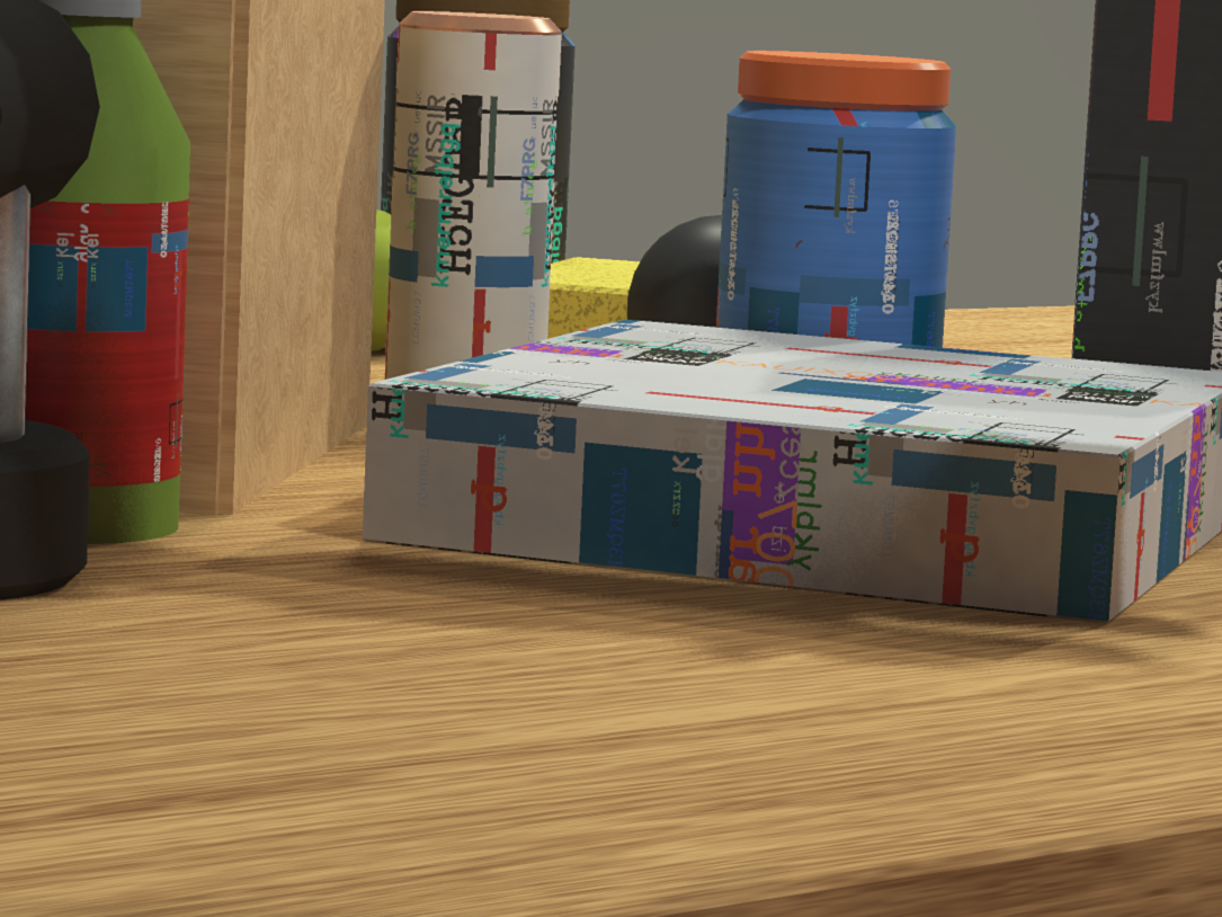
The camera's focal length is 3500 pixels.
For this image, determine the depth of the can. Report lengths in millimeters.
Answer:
1121 mm
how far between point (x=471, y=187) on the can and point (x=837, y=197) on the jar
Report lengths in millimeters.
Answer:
123 mm
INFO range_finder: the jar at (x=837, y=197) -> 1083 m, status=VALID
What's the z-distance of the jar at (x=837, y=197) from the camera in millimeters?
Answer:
Roughly 1083 mm. The 1083 m figure must have the wrong number or unit.
